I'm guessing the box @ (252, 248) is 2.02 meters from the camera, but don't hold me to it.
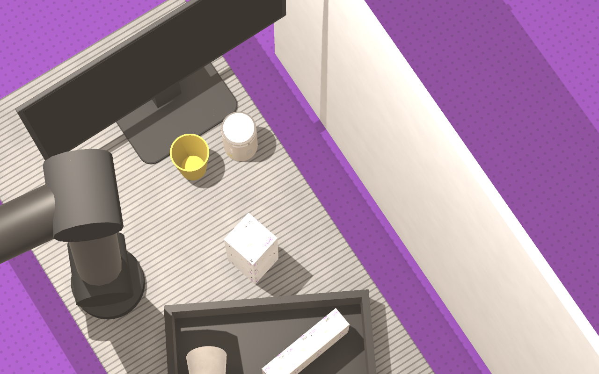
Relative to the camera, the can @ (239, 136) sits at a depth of 2.9 meters.
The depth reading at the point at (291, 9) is 3.37 meters.
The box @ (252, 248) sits 2.78 meters from the camera.
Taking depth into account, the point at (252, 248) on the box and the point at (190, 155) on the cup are 0.31 meters apart.
